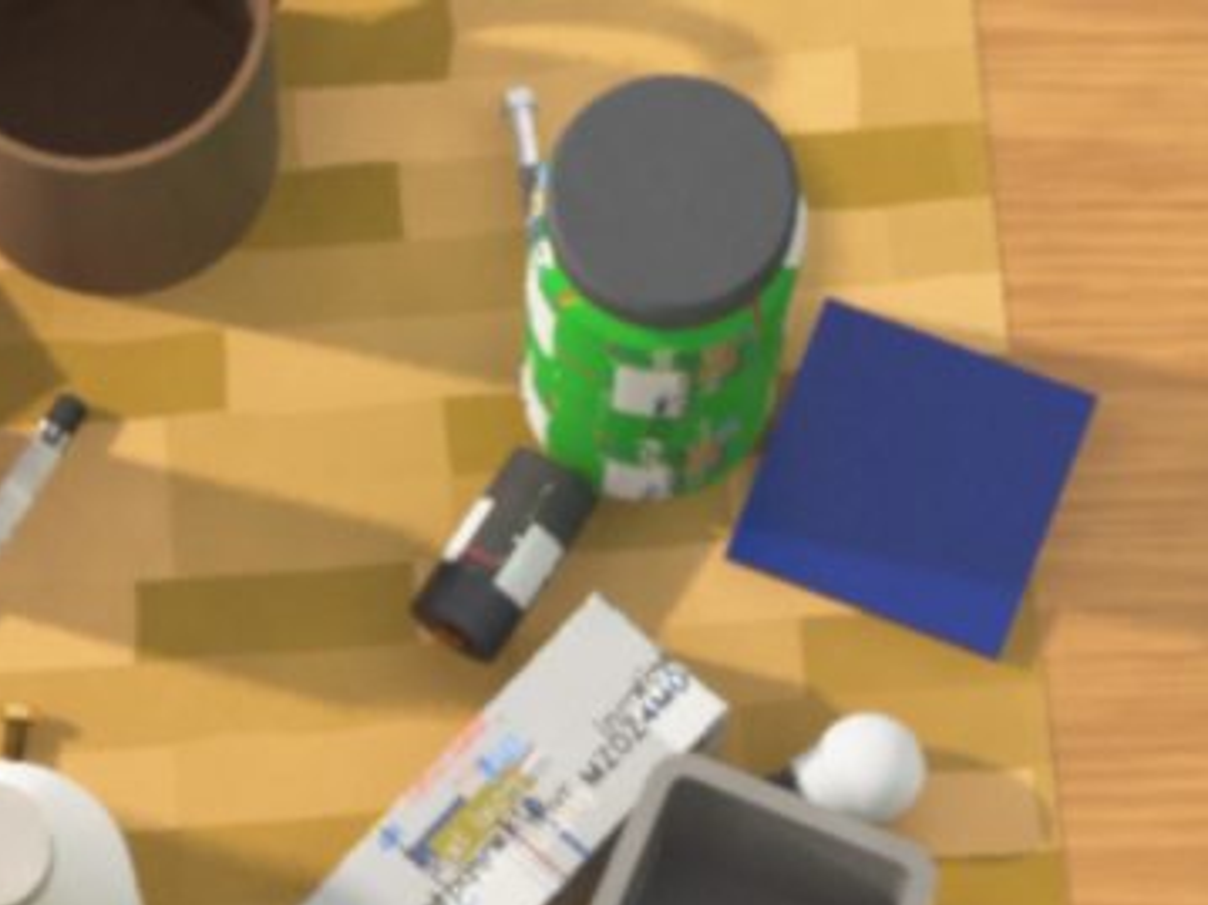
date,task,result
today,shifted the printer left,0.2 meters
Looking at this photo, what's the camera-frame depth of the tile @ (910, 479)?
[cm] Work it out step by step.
Real span ≈ 7.4 cm
Edge pixels: (775, 427), (1049, 529)
Apparent span = sqrt((1049 - 775)^2 + (529 - 427)^2) = 292 px
Focal length ≈ 5250 px
Depth = focal length * real span / apparent span = 5250 * 7.4 / 292 = 133.0 cm
